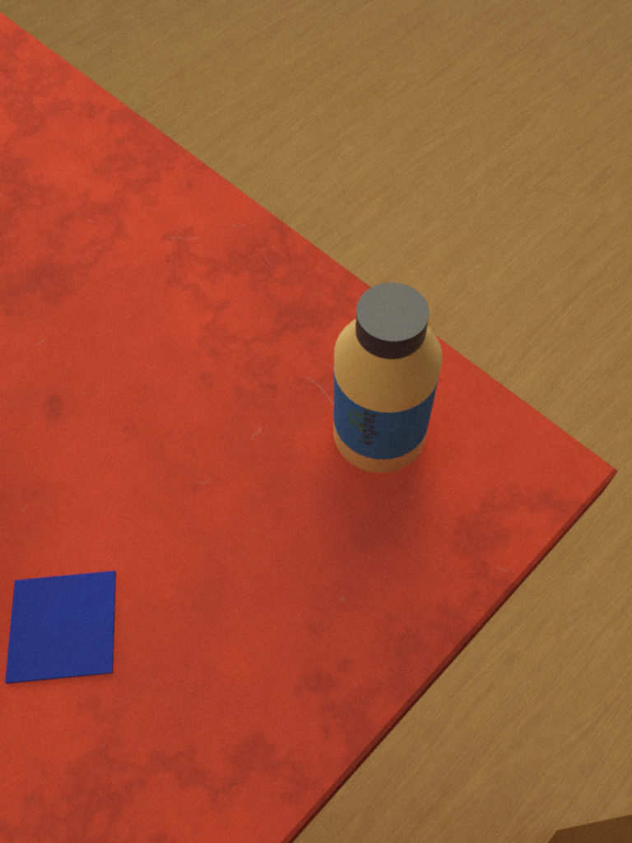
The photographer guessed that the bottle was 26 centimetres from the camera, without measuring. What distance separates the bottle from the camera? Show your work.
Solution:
True span ≈ 4.6 cm
Edge pixels: (333, 375), (438, 379)
Apparent span = √((438 - 333)² + (379 - 375)²) = 105 px
Focal length ≈ 810 px
Distance from the camera = focal length · true span / apparent span = 810 · 4.6 / 105 = 35.5 cm
